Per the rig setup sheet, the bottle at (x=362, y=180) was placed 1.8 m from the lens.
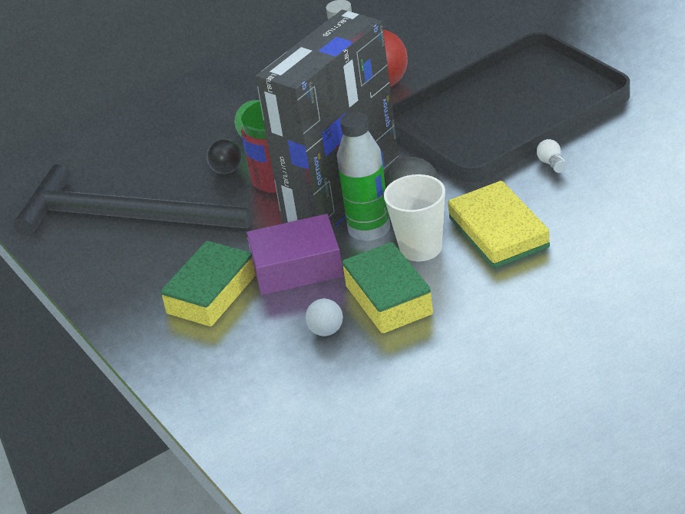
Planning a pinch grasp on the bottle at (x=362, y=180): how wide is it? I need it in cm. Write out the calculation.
Distance from the camera ≈ 180.0 cm (your figure)
Endpoints: (340, 179), (383, 173)
Span in pixels = √((383 - 340)² + (179 - 173)²) = 43 px
Focal length ≈ 1630 px
True span = distance from the camera × span in pixels / focal length = 180.0 × 43 / 1630 = 4.7 cm
